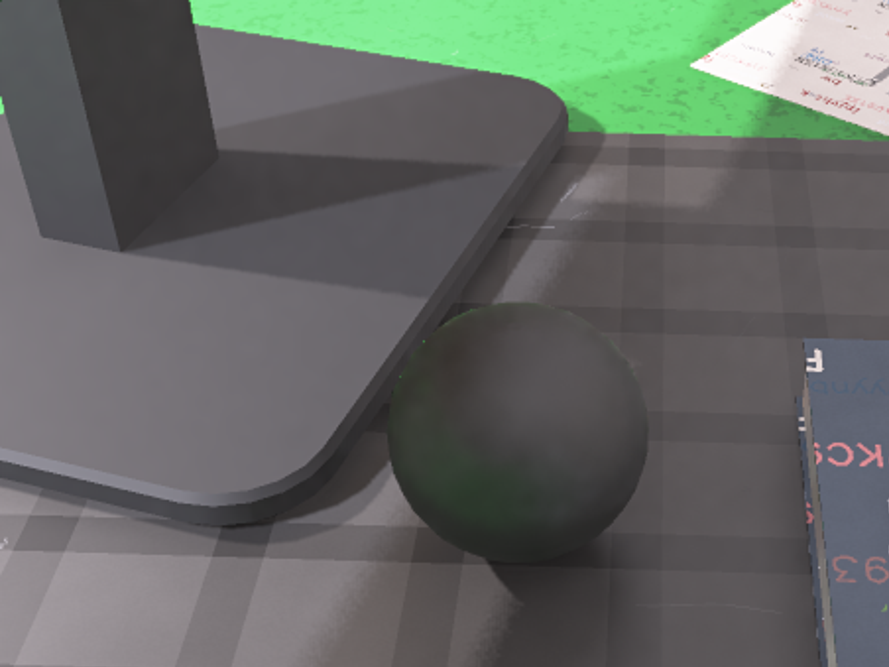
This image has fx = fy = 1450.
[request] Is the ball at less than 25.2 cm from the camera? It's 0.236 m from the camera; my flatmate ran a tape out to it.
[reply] yes
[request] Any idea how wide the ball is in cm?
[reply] 4.4
